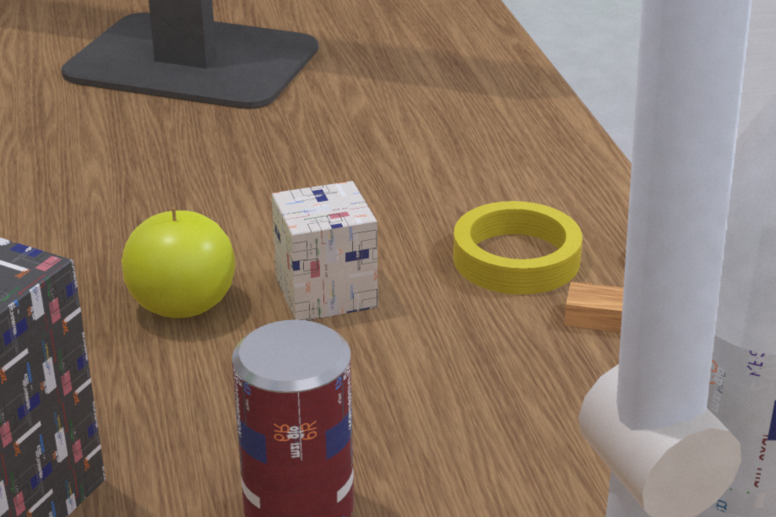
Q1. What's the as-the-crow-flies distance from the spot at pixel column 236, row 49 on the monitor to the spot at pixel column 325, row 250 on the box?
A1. 18.8 inches.

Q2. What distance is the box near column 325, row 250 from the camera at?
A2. 38.2 inches.

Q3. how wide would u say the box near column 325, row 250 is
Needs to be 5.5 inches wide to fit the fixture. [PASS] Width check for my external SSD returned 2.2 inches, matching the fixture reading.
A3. 3.1 inches.

